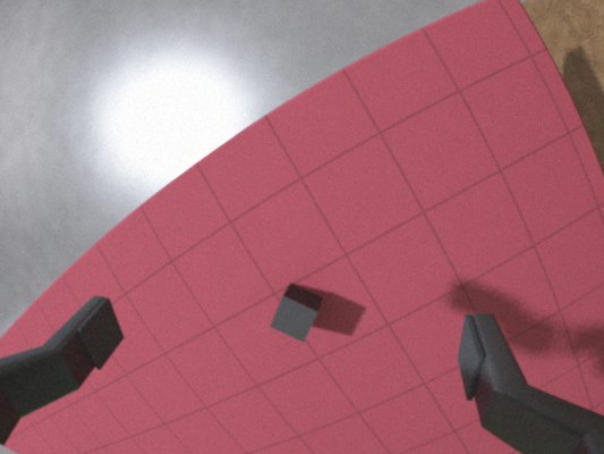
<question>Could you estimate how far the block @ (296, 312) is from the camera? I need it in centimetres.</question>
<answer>The depth is 19 centimetres.</answer>
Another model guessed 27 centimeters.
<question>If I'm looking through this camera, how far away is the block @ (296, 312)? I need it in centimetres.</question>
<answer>I'd say 19 centimetres.</answer>
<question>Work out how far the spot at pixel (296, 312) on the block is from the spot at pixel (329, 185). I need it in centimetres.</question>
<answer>I'd say 6.6 centimetres.</answer>
